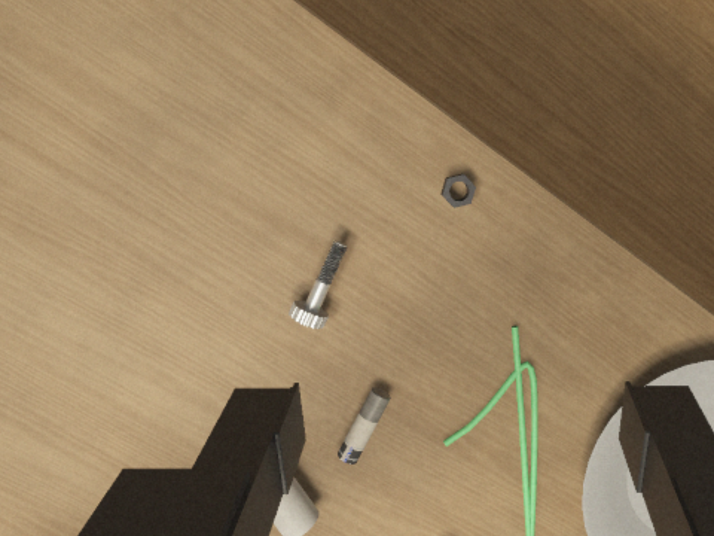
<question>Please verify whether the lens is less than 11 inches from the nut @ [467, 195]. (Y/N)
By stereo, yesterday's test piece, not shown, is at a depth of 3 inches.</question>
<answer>N</answer>
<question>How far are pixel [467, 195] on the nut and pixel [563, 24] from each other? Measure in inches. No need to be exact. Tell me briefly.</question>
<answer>Straight-line distance, pixel [467, 195] on the nut to pixel [563, 24]: 33 inches.</answer>
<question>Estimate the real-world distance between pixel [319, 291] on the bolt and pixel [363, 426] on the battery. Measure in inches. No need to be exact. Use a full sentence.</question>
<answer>The segment joining pixel [319, 291] on the bolt and pixel [363, 426] on the battery has a length of 4 inches.</answer>
